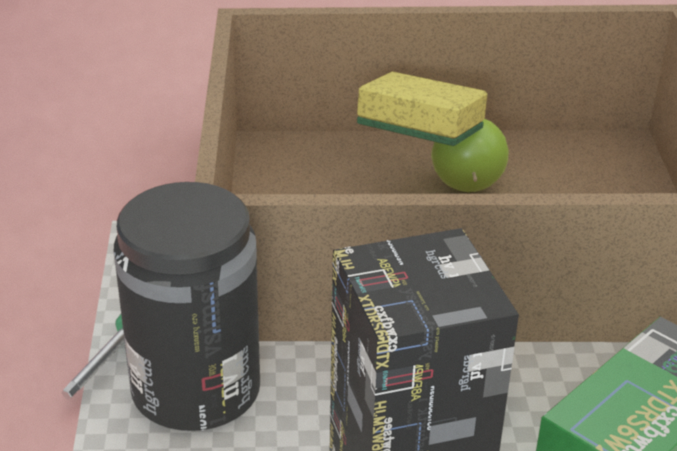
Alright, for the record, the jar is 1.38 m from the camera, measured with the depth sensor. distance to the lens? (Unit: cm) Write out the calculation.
Distance = 138.0 cm (as stated)
Answer: 138.0 cm
